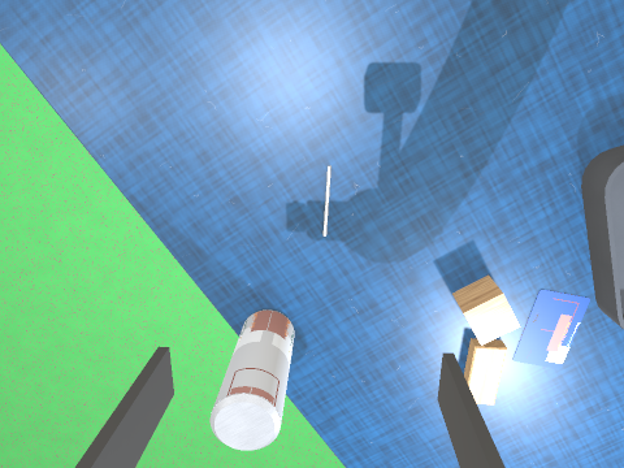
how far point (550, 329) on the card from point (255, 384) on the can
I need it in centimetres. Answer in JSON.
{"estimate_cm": 30.8}
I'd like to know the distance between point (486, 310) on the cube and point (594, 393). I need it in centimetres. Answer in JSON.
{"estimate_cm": 19.6}
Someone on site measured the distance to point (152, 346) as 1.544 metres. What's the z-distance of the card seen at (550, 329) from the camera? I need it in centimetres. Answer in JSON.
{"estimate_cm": 44.2}
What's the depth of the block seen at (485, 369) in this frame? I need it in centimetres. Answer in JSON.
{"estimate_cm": 44.1}
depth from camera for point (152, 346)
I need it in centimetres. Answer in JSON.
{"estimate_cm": 154.4}
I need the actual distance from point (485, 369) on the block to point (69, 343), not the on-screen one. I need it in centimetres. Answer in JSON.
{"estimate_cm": 151.9}
